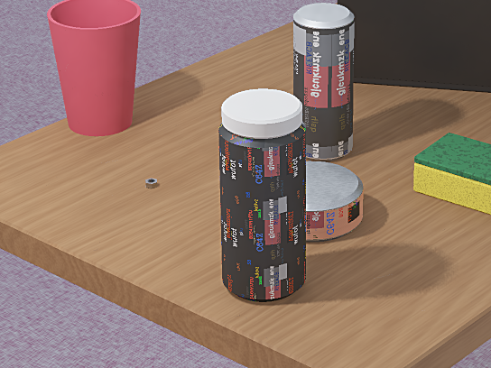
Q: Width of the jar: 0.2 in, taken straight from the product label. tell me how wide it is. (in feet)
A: Roughly 0.2 feet. The 0.2 in figure must have the wrong number or unit.
